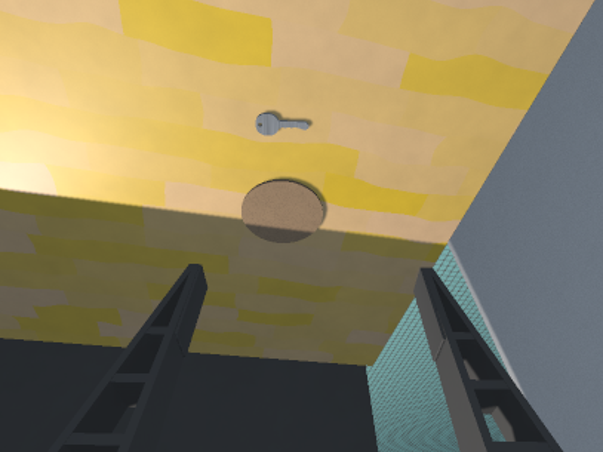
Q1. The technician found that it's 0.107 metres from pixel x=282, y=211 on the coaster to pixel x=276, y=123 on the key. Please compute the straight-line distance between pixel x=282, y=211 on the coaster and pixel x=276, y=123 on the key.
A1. 0.107 metres

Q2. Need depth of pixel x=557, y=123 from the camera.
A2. 0.603 metres

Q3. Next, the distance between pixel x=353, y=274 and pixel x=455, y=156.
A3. 0.206 metres

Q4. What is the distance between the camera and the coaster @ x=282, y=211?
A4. 0.386 metres

